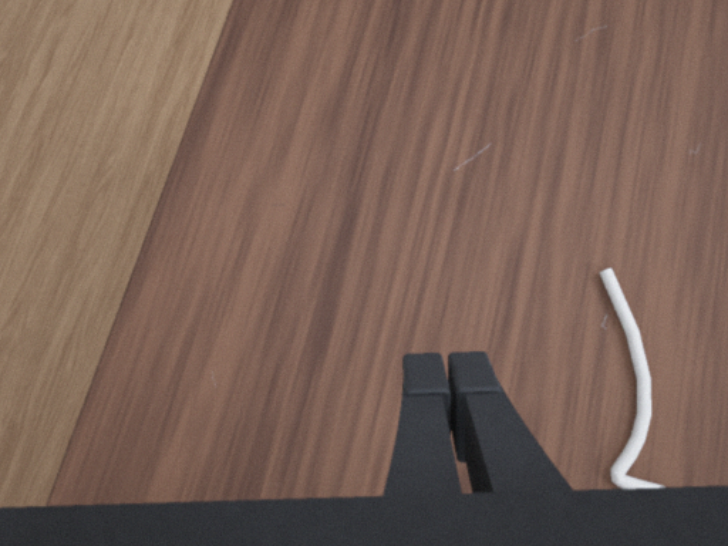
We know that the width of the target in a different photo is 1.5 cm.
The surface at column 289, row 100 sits 25.2 cm from the camera.
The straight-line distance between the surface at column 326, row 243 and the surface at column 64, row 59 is 119.7 cm.
